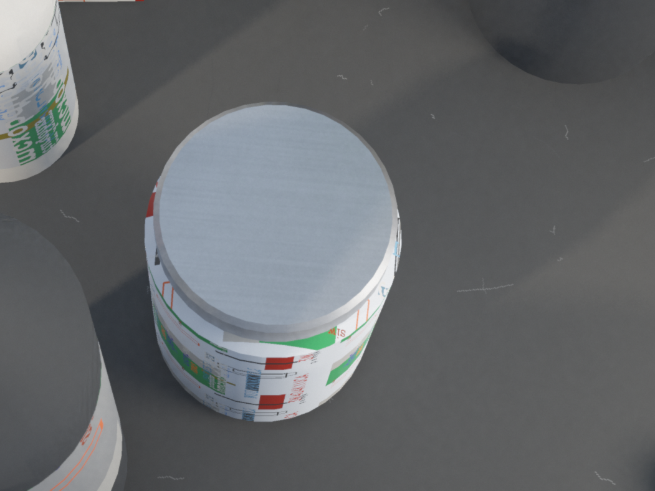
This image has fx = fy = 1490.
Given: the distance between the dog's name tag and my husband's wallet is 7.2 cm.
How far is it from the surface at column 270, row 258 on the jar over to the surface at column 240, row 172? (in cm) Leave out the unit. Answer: 3
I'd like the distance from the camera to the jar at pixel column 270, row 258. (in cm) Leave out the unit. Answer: 46.1
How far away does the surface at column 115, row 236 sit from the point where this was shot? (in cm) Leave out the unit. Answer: 59.3
